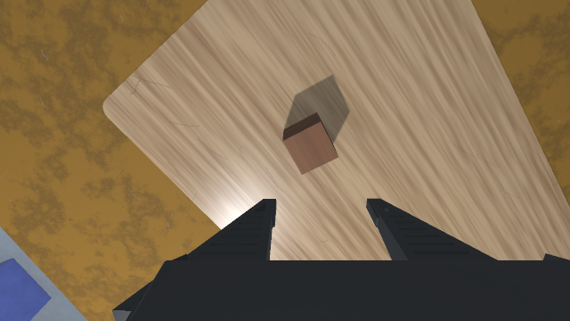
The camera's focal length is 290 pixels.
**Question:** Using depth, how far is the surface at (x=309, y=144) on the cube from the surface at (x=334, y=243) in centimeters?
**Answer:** 10.7 centimetres

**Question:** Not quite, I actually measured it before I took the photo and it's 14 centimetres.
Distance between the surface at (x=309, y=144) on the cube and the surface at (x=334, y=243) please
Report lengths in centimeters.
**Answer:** 14 centimetres

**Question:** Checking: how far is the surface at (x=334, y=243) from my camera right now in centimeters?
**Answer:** 32.5 centimetres

